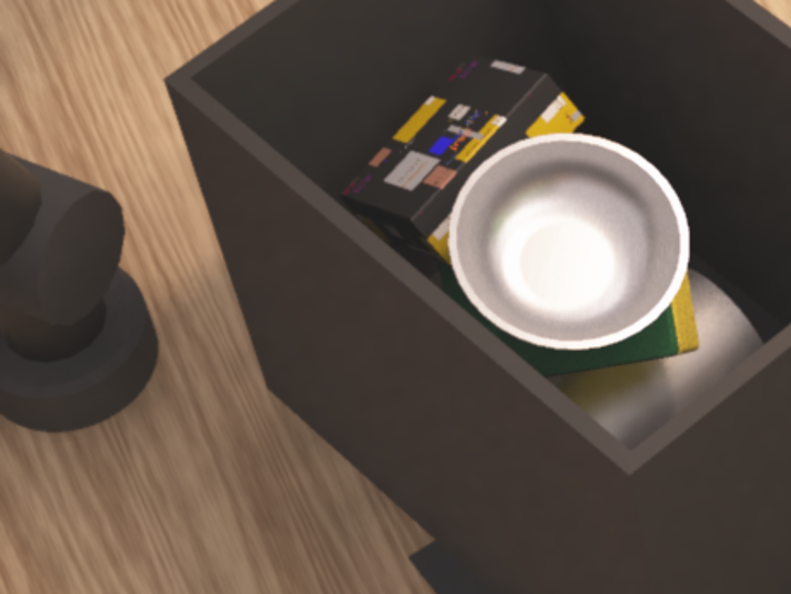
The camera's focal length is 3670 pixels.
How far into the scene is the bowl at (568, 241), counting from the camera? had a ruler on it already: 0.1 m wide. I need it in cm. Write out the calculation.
Physical size = 10.0 cm (as stated)
Edge pixels: (450, 242), (687, 242)
Size in pixels = 687 - 450 = 237 px
Distance = focal length * physical size / size in pixels = 3670 * 10.0 / 237 = 154.9 cm
